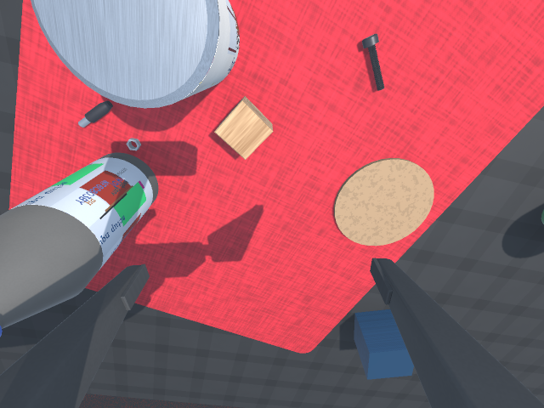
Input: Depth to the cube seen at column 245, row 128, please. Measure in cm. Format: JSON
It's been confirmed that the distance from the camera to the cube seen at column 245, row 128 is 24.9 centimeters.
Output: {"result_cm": 24.9}
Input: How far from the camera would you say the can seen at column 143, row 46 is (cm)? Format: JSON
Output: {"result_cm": 13.4}
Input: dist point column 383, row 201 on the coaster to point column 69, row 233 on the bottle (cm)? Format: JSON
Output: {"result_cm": 32.1}
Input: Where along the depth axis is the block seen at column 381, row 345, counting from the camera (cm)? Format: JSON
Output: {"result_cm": 38.4}
